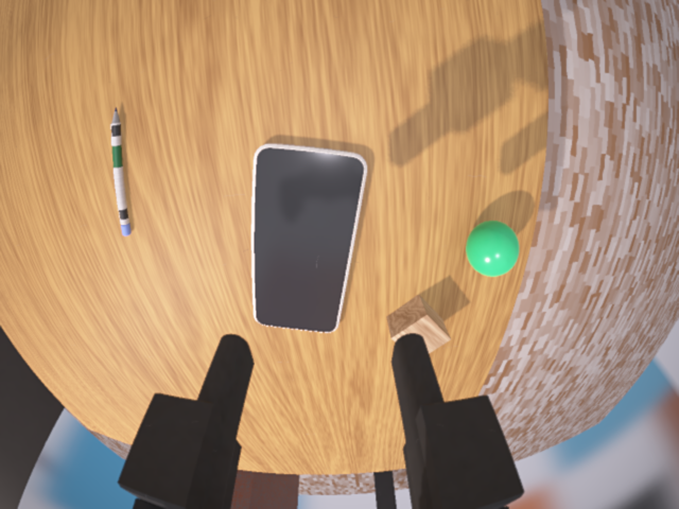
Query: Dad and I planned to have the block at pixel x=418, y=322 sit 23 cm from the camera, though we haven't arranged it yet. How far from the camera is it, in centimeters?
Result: 20.3
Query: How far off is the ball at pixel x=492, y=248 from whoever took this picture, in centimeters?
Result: 16.3
